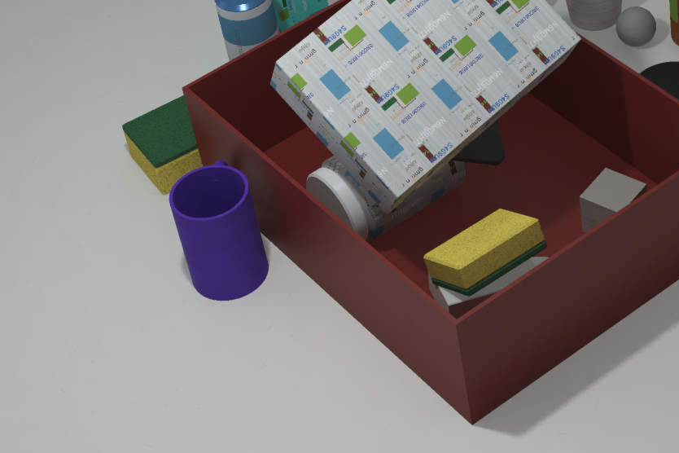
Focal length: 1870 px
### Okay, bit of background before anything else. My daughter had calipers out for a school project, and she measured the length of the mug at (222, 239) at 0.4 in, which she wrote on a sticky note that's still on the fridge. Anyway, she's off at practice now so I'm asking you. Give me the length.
That 0.4 in doesn't fit this picture. I'd estimate 0.4 ft.

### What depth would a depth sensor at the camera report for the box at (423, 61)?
5.1 ft

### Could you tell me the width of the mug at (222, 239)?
0.2 ft

